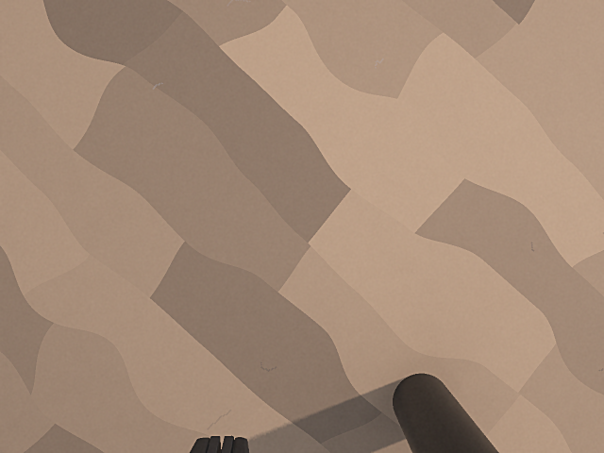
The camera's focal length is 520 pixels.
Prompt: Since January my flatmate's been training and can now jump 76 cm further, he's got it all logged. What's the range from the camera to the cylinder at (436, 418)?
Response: Somewhere near 17 cm.

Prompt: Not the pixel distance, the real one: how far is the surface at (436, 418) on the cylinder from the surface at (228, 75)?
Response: They're about 15 cm apart.

